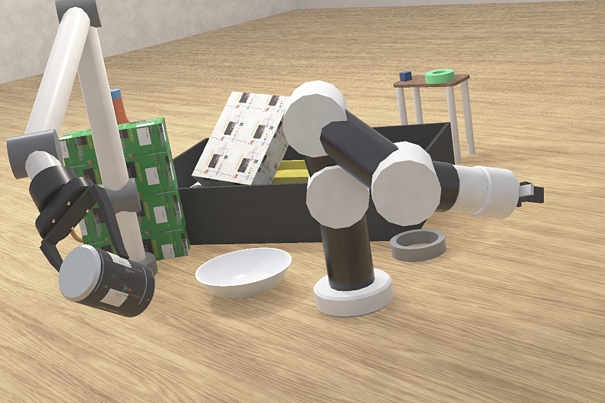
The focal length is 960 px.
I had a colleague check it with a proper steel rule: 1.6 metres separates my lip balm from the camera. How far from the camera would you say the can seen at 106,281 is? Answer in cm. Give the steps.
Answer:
Real span: about 7.2 cm
Edge pixels: (97, 308), (115, 255)
Span in the image = sqrt((115 - 97)^2 + (308 - 255)^2) = 56 px
Depth = focal length * real span / span in the image = 960 * 7.2 / 56 = 123.4 cm
